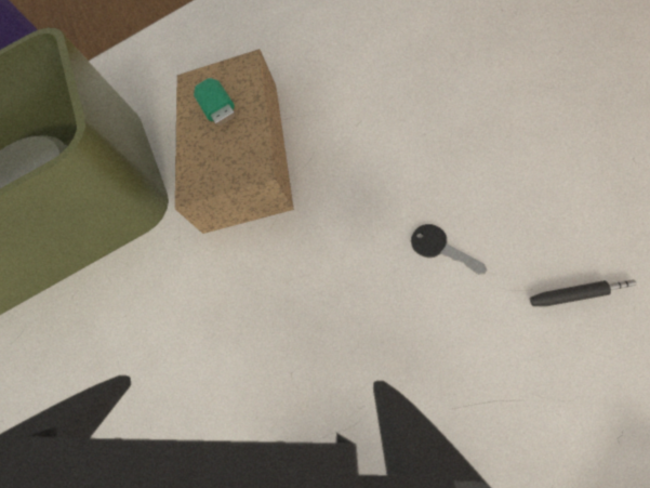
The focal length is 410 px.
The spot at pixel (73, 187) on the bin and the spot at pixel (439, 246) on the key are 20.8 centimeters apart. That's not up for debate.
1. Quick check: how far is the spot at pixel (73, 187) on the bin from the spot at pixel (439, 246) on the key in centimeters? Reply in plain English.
A string stretched from the spot at pixel (73, 187) on the bin to the spot at pixel (439, 246) on the key would measure 20.8 centimeters.
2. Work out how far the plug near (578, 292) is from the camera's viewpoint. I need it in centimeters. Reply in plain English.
The plug near (578, 292) has a depth from the camera of 19.5 centimeters.
